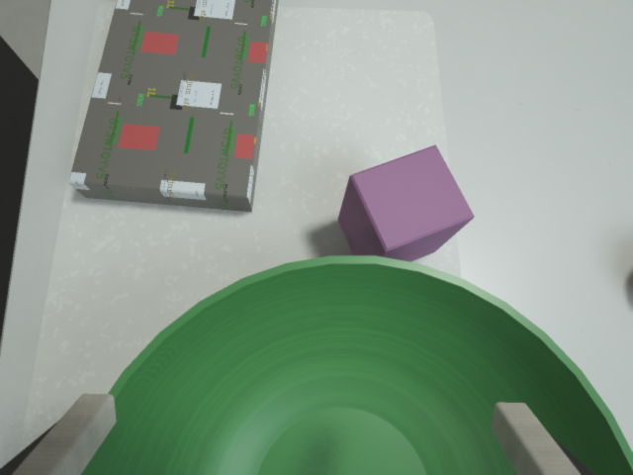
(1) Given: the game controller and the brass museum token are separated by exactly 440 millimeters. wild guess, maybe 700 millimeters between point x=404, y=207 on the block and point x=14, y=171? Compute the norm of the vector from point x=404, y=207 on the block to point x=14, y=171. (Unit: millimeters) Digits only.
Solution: 863
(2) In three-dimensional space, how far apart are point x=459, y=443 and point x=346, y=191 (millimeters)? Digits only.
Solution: 123
